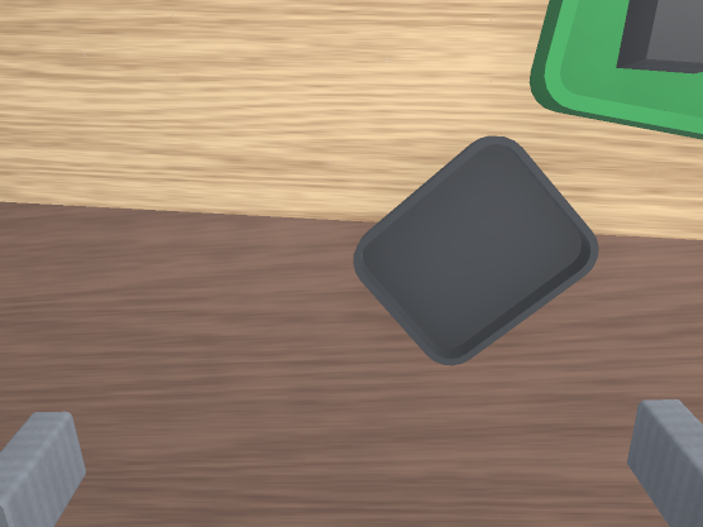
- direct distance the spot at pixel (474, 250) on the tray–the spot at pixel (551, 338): 79 mm
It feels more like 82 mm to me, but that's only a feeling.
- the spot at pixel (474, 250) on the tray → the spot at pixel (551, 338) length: 79 mm
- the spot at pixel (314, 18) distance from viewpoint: 333 mm
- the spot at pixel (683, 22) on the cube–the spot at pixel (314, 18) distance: 198 mm
